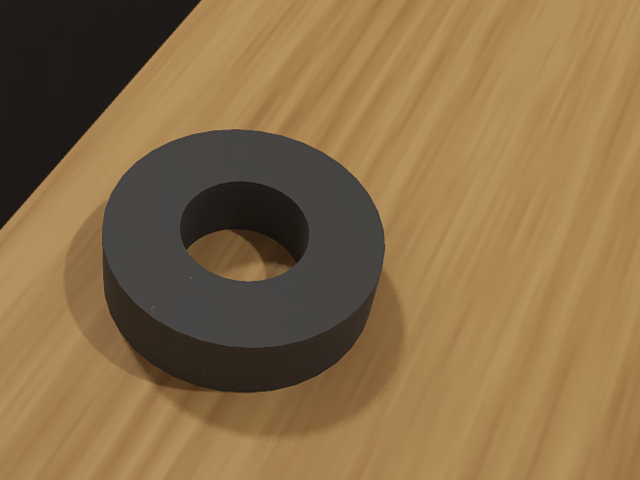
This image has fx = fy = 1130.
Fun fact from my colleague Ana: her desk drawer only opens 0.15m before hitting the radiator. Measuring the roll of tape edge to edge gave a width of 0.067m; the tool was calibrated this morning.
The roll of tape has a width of 0.067m.
